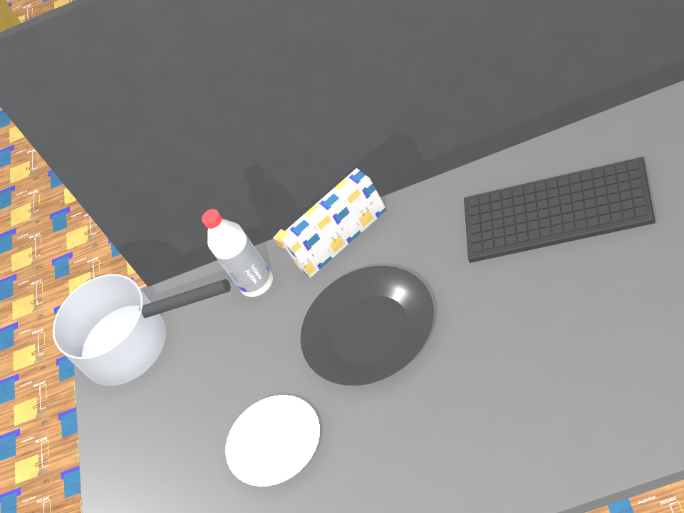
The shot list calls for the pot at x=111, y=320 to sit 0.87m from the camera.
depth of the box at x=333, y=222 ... 2.24m
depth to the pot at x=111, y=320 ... 2.38m
